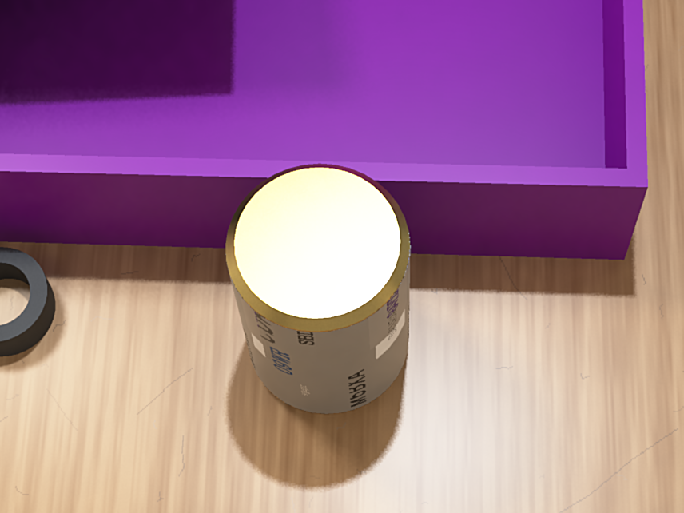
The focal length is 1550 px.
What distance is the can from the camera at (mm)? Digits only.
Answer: 610
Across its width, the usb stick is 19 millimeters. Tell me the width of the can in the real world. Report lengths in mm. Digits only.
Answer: 72
